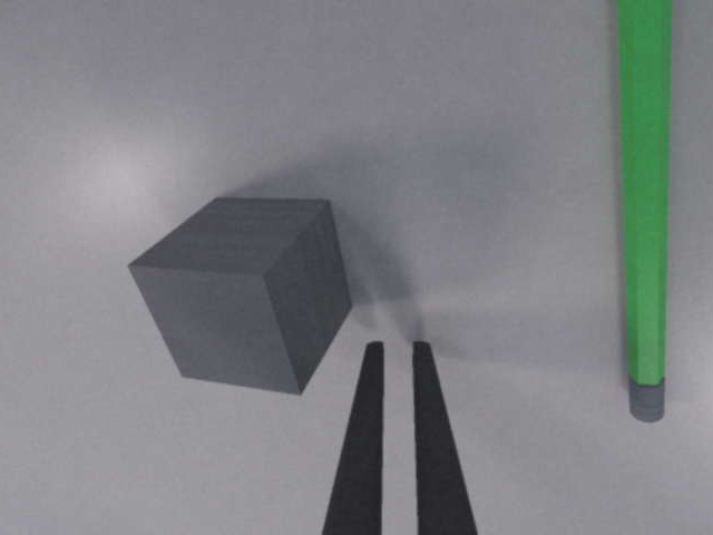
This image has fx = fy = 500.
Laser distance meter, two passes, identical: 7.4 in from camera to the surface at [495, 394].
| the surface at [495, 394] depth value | 7.4 in. |
